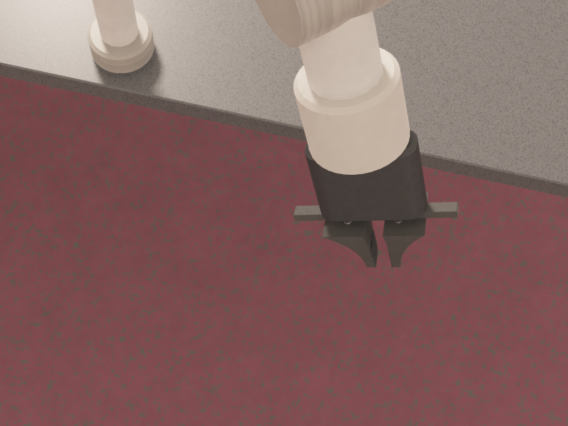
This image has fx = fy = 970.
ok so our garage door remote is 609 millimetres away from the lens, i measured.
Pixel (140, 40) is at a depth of 1141 millimetres.
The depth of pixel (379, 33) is 1197 millimetres.
